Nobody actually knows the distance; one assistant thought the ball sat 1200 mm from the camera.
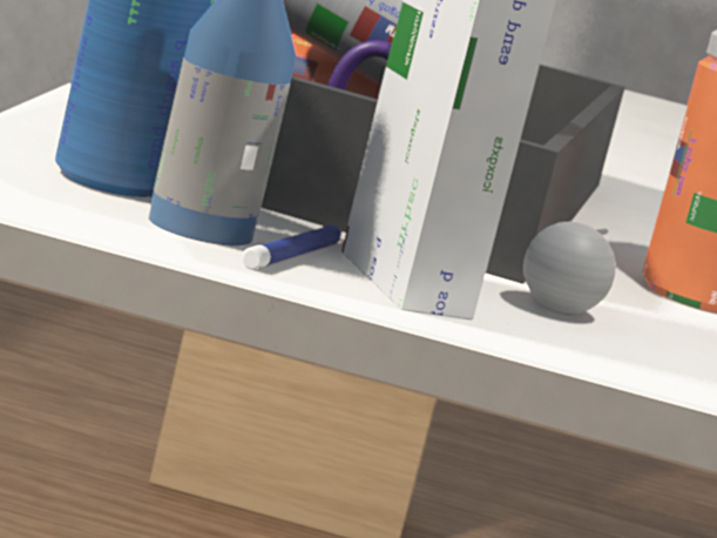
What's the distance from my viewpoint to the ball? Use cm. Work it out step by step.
Real size: about 4.7 cm
Edge pixels: (523, 267), (615, 267)
Size in the image = 615 - 523 = 92 px
Focal length: about 1920 px
Distance = focal length * real size / size in the image = 1920 * 4.7 / 92 = 98.1 cm
